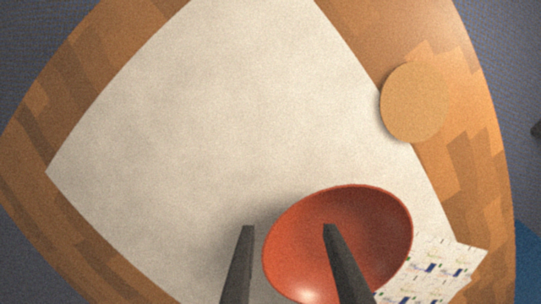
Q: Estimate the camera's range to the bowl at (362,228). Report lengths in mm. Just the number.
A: 341
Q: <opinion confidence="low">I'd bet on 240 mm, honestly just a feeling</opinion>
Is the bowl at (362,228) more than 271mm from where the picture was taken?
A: yes
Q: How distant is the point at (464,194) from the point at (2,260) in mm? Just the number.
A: 2458
